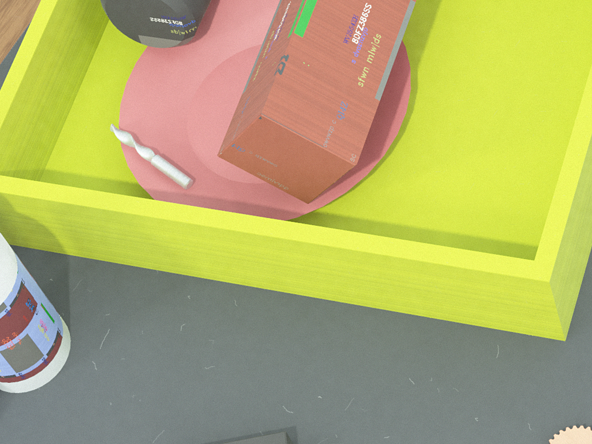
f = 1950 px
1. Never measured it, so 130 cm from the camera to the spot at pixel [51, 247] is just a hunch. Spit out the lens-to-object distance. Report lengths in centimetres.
Depth: 131.8 cm.
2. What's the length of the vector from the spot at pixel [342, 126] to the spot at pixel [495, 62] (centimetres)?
I get 15.9 cm.
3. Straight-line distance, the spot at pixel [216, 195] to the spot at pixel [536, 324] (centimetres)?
That's roughly 24.2 cm.
